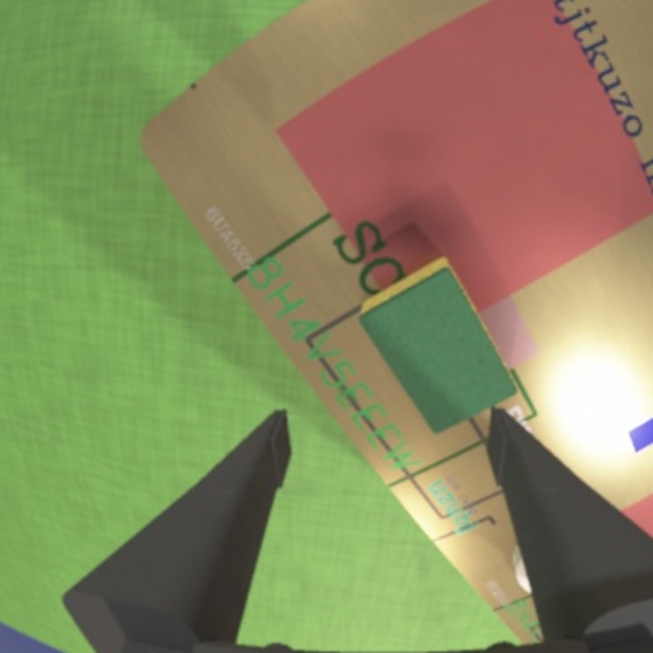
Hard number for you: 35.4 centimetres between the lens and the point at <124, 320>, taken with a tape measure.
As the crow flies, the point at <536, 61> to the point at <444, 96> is 6.4 centimetres.
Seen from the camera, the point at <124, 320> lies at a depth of 35.4 centimetres.
